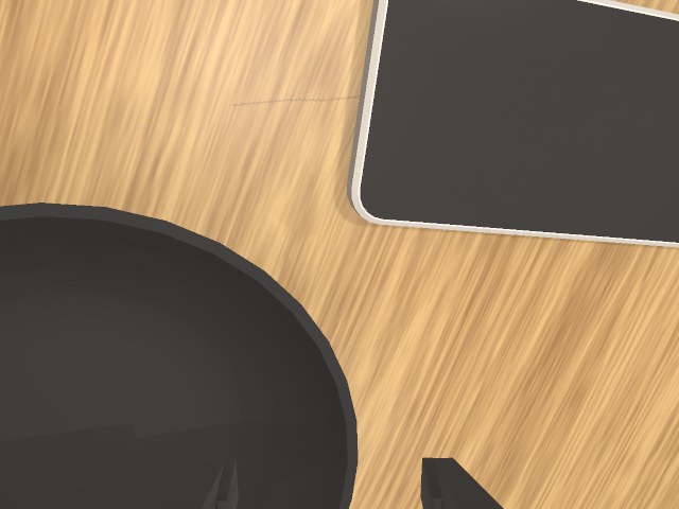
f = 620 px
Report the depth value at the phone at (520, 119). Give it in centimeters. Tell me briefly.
Roughly 17.8 cm from the viewpoint.
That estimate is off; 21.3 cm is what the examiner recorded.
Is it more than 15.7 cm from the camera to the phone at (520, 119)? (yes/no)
Yes
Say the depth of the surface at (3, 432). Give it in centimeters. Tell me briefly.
Depth: 20.6 cm.
